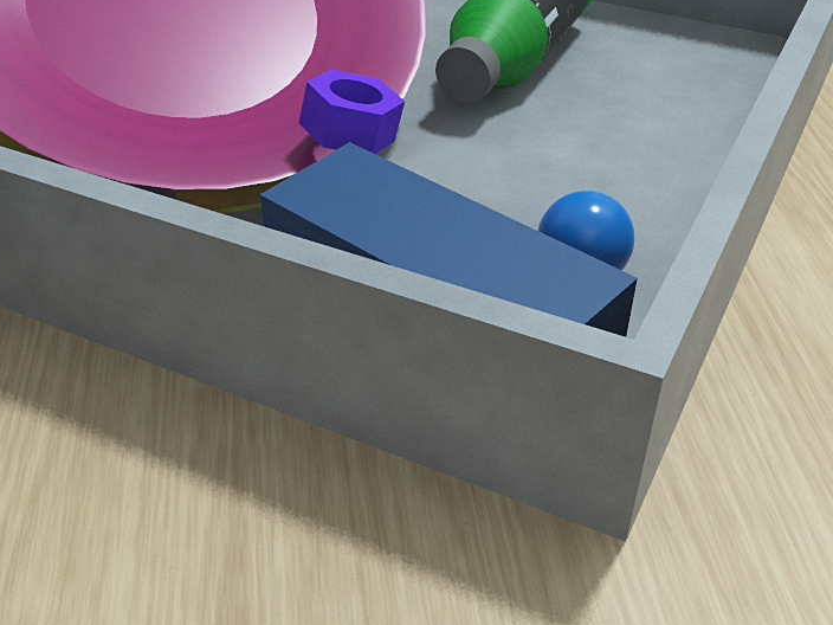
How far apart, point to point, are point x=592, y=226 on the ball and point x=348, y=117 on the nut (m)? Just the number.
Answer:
0.115
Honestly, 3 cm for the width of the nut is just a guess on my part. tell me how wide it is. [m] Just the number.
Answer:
0.043
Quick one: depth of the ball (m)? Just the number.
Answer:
0.428
